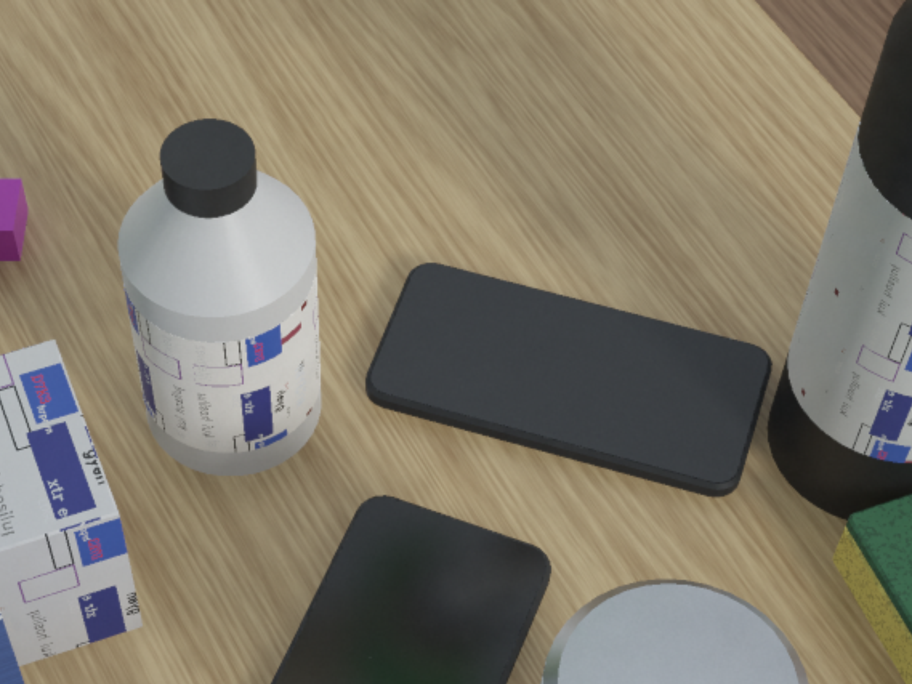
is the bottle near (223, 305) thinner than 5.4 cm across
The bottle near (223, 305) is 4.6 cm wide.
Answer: Yes
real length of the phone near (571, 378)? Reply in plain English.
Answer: 10.3 cm end to end.
